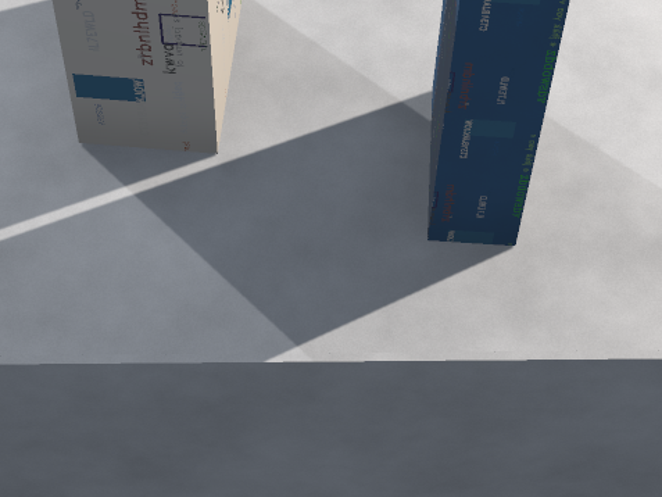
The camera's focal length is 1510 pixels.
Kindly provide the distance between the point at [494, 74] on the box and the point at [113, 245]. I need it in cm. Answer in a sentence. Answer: The 3D distance between the point at [494, 74] on the box and the point at [113, 245] comes to 18.5 centimeters.
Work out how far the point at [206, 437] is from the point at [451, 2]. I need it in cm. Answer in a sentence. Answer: The 3D distance between the point at [206, 437] and the point at [451, 2] comes to 22.2 centimeters.
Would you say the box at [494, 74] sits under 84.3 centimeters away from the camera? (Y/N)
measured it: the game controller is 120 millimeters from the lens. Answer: Y
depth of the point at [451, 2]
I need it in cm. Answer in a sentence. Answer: The camera is separated from the point at [451, 2] by 57.1 centimeters.
